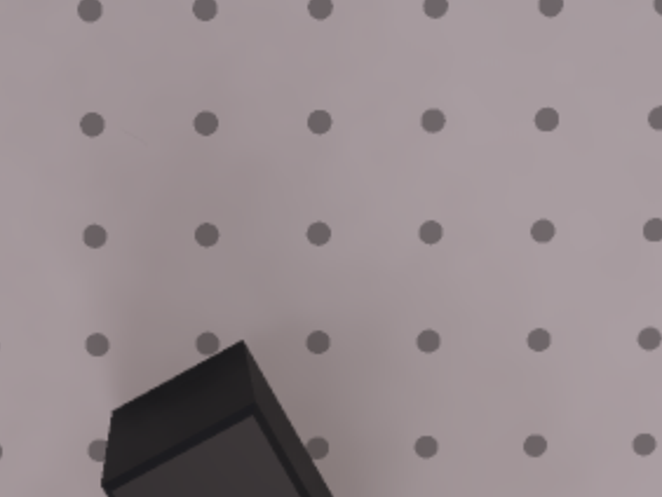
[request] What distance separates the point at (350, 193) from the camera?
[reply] 26.9 cm.
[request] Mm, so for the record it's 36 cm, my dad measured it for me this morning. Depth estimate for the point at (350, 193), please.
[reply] 36 cm.
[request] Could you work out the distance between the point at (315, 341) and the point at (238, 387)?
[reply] 4.9 cm.
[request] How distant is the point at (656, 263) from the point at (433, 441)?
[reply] 7.8 cm.
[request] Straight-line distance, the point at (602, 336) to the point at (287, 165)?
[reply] 10 cm.
